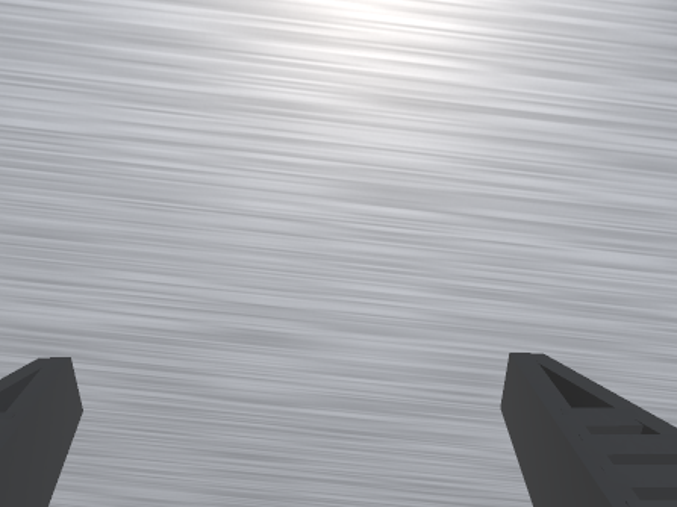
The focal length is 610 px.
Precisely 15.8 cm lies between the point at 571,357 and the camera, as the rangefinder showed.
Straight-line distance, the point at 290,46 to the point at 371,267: 5.3 cm.
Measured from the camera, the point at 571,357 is 15.8 cm away.
